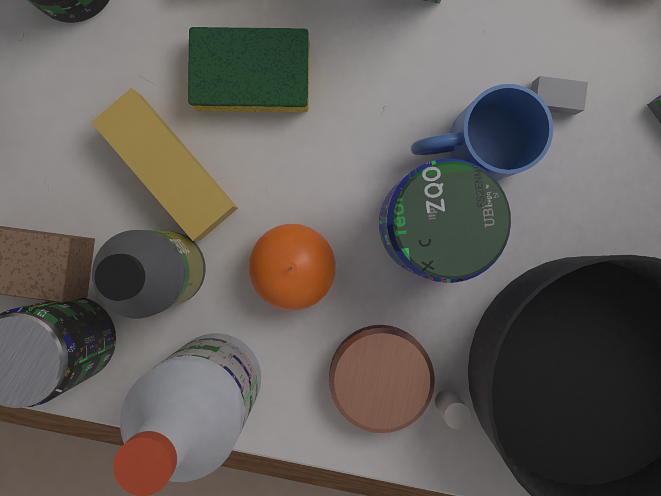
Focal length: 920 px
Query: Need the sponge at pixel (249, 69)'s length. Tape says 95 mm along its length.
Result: 95 mm
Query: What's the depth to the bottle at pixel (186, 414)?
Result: 538 mm
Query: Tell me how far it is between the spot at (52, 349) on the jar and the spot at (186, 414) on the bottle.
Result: 135 mm
